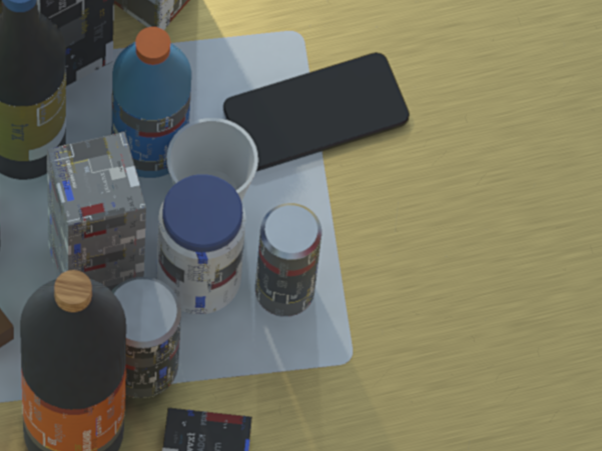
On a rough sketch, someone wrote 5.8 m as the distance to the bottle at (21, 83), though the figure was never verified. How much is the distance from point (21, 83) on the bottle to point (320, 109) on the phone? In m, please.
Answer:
0.33 m or so.
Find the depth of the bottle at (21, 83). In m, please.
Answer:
Close to 3.76 m.
